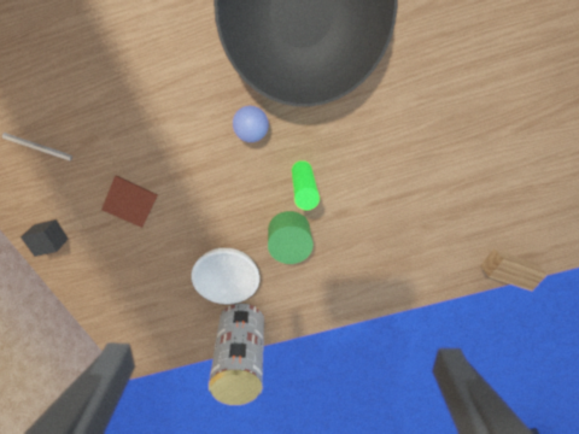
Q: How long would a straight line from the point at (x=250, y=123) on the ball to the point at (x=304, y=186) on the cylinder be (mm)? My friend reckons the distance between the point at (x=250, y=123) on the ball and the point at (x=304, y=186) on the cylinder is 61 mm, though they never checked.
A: About 84 mm.
